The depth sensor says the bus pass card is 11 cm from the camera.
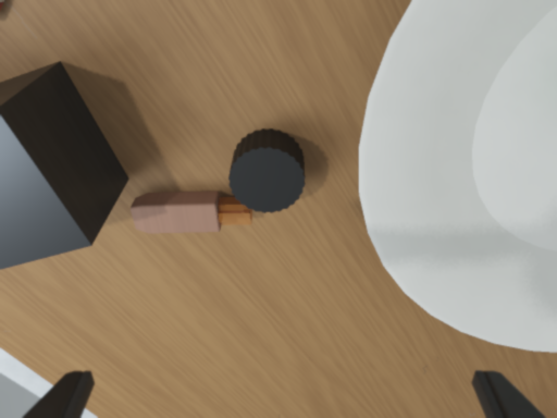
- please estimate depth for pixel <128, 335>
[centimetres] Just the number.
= 28.5
